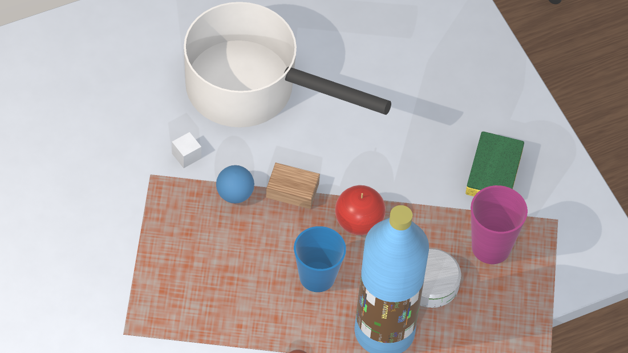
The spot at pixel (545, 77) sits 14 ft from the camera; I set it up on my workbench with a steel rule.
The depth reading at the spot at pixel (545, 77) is 14 ft.
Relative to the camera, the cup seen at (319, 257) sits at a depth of 10.1 ft.
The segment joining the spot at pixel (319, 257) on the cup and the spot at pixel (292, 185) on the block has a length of 0.4 ft.
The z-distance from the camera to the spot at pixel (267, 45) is 10.8 ft.
